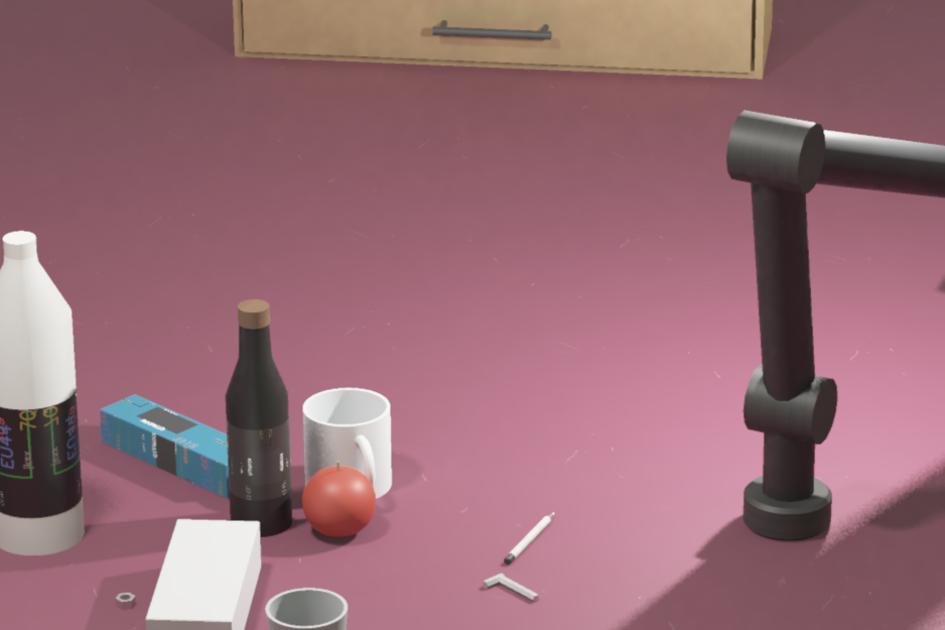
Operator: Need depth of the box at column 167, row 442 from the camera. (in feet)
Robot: 12.2
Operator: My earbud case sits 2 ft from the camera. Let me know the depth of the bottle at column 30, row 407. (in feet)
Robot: 11.5
